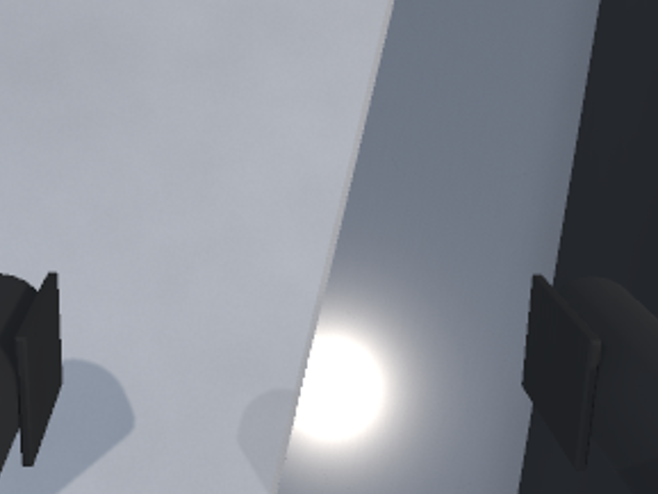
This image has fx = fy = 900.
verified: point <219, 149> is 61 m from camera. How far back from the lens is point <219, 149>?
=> 61 m can't be right. It looks like about 0.23 m.
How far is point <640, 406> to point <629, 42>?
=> 0.823 m
